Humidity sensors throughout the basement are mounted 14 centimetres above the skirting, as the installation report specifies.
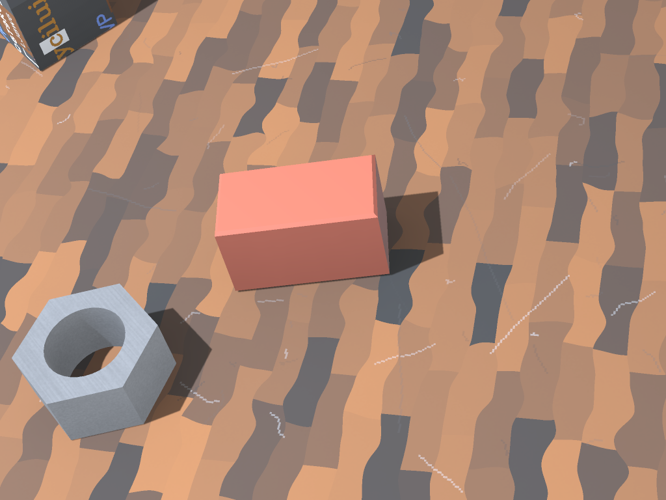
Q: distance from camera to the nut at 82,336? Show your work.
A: Real size: about 3.9 cm
Opposite edges: (42, 402), (152, 319)
Apparent size = sqrt((152 - 42)^2 + (402 - 319)^2) = 138 px
Focal length: about 1120 px
Distance from the camera = focal length * real size / apparent size = 1120 * 3.9 / 138 = 31.7 cm
